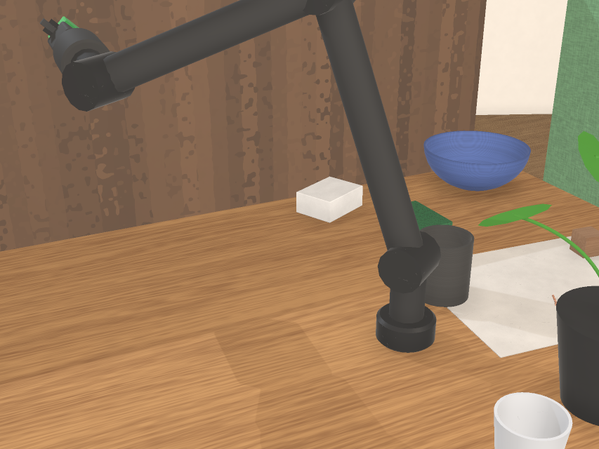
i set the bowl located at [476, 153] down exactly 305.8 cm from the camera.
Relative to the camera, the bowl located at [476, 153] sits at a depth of 305.8 cm.
